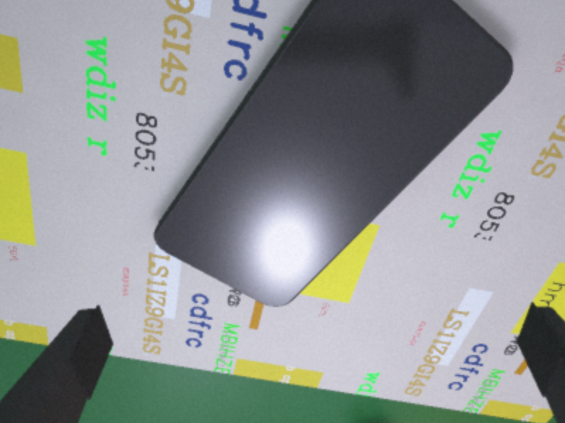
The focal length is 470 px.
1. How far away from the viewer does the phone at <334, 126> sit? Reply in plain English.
The distance between the lens and the phone at <334, 126> is 182 mm.
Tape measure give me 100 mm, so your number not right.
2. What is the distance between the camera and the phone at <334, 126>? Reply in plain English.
The depth at the phone at <334, 126> is 100 mm.
